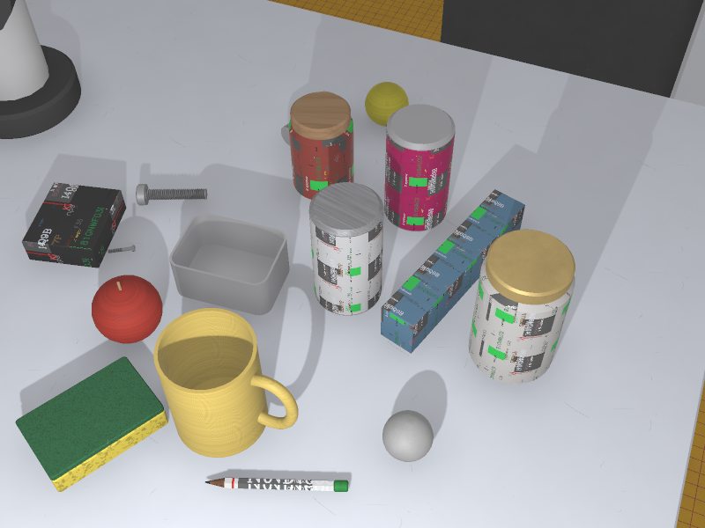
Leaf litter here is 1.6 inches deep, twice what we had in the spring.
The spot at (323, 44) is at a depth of 43.6 inches.
